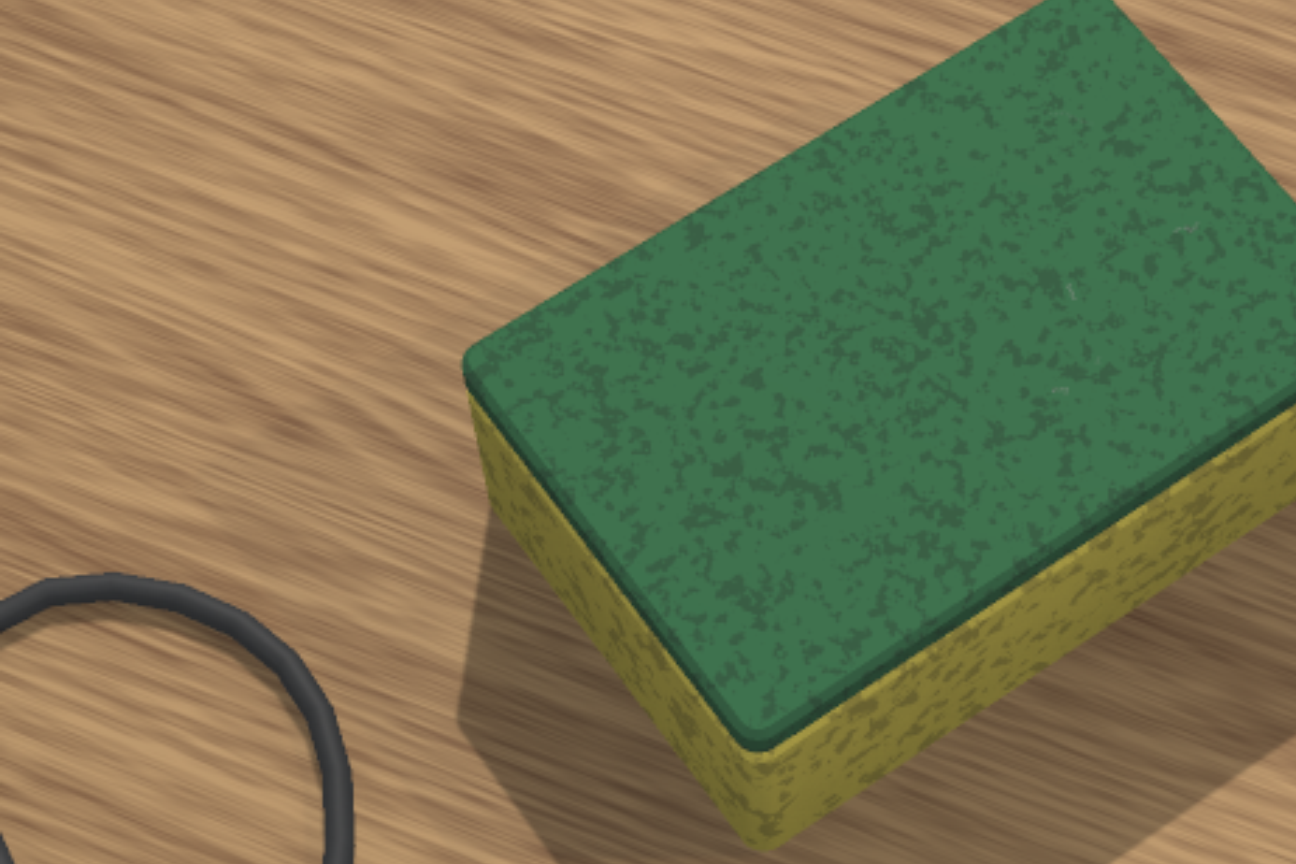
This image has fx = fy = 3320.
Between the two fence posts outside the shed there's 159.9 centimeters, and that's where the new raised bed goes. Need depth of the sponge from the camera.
Approx. 41.7 centimeters.
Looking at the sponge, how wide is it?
Approx. 7.5 centimeters.
